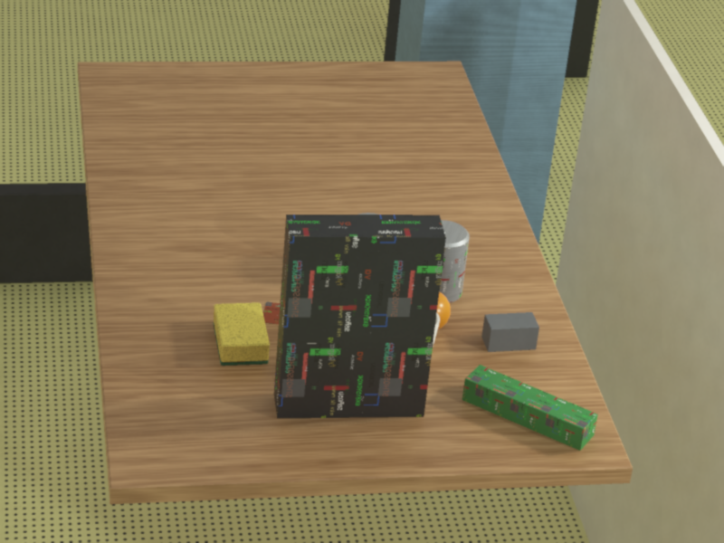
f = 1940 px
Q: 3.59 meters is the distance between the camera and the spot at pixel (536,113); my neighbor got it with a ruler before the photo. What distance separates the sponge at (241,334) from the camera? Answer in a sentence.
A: The depth is 2.48 meters.
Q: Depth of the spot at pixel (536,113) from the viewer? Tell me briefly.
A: 3.59 meters.
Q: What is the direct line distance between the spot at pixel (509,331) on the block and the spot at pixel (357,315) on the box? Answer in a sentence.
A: It comes to 0.29 meters.
